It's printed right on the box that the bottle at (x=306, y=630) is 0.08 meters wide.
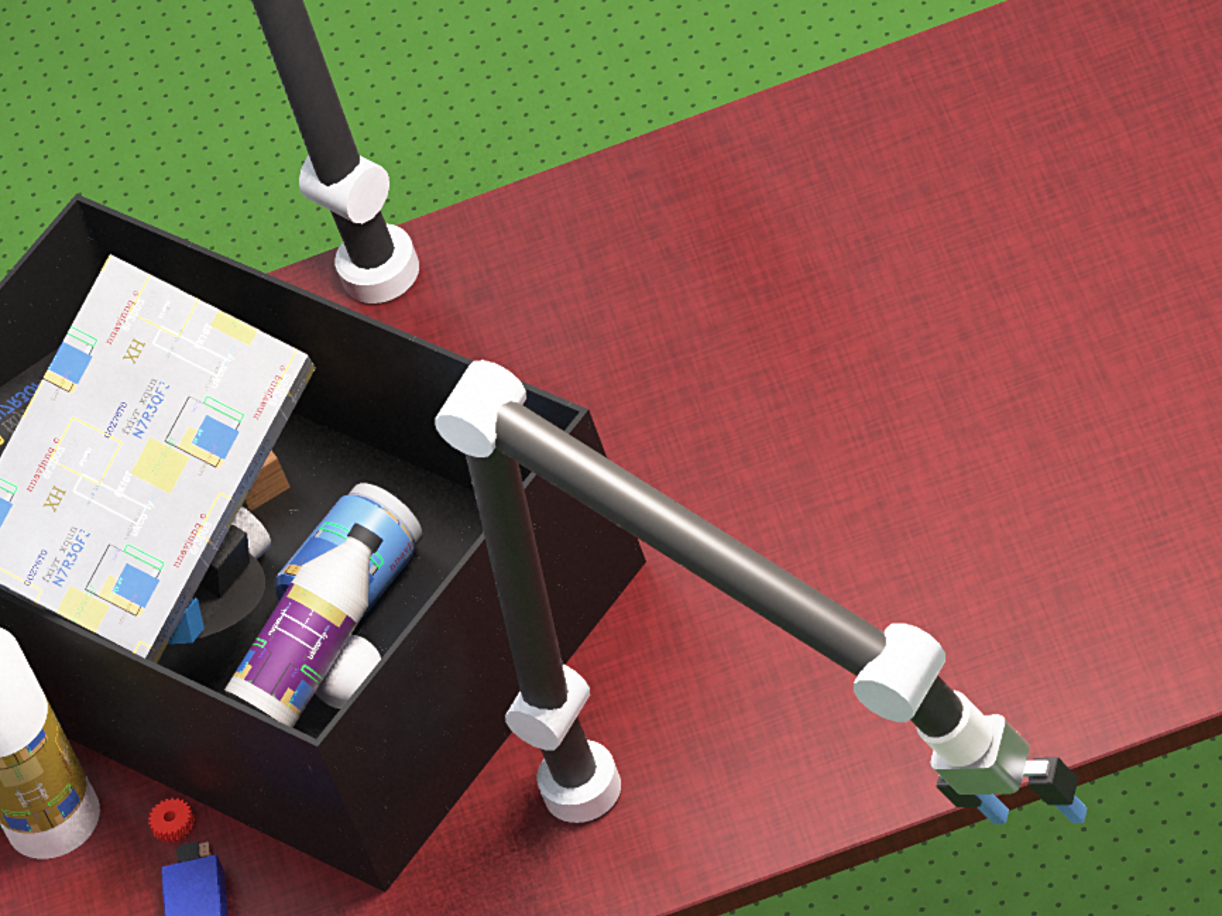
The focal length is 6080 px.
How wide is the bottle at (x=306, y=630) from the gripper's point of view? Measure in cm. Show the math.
Physical span = 8.0 cm (as stated)
So the width is 8.0 cm.
